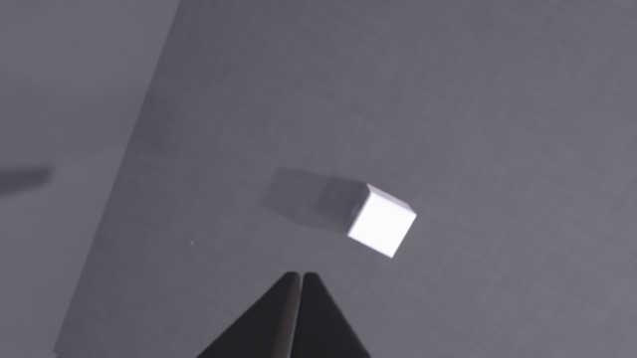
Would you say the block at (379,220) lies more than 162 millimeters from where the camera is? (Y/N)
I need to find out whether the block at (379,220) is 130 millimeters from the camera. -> Y
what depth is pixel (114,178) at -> Roughly 263 millimeters
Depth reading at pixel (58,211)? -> Roughly 218 millimeters
